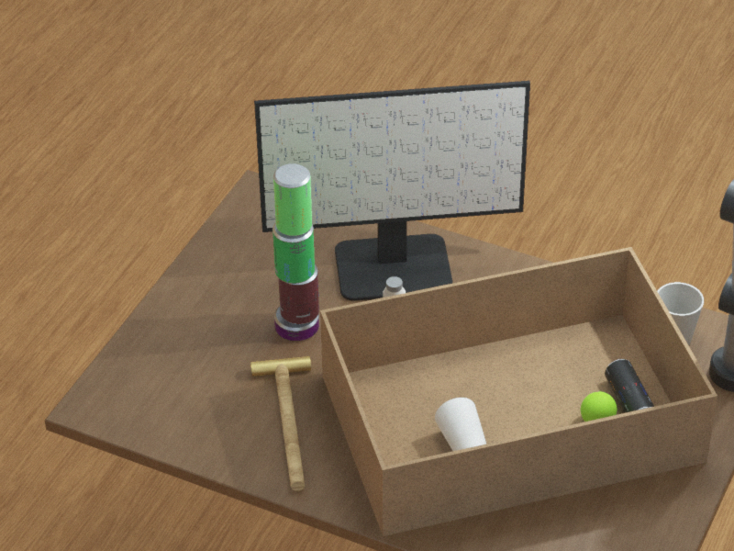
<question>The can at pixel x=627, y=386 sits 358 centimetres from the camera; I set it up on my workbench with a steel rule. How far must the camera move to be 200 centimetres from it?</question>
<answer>158 centimetres</answer>
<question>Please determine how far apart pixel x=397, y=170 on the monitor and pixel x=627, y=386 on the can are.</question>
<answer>59 centimetres</answer>
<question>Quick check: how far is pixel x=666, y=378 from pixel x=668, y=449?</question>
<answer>19 centimetres</answer>
